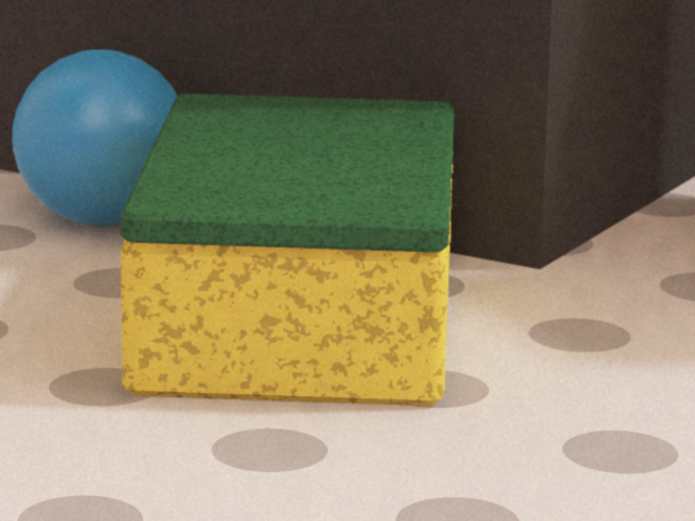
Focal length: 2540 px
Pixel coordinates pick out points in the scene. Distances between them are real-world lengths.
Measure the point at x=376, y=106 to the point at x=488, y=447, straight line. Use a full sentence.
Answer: Going straight from the point at x=376, y=106 to the point at x=488, y=447 covers 12.1 centimeters.
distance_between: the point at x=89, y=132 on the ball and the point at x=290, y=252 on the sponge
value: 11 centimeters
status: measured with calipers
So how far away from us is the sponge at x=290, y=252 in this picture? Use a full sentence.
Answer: The distance between the lens and the sponge at x=290, y=252 is 48.4 centimeters.
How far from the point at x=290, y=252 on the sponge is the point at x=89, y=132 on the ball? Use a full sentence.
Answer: The Euclidean distance from the point at x=89, y=132 on the ball to the point at x=290, y=252 on the sponge measures 11 centimeters.
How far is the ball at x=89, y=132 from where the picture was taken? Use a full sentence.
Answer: The z-distance from the camera to the ball at x=89, y=132 is 57.9 centimeters.
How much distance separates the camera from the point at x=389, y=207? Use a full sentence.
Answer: The distance from the camera to the point at x=389, y=207 is 49 centimeters.
